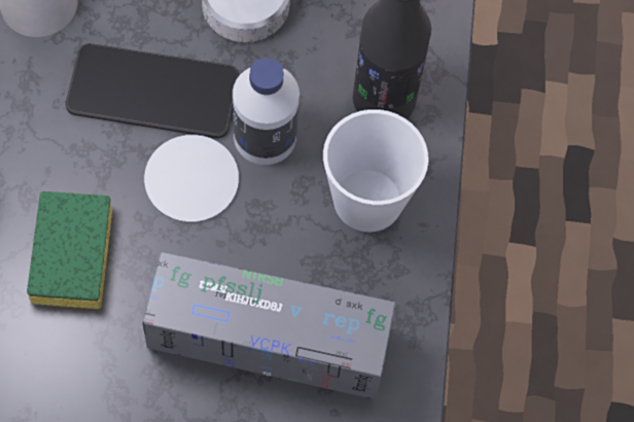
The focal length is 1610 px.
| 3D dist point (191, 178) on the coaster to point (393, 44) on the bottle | 0.24 metres |
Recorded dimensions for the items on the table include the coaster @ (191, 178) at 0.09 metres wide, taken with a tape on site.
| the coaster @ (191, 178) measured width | 0.09 metres |
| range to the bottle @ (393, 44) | 1.44 metres |
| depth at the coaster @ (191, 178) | 1.57 metres |
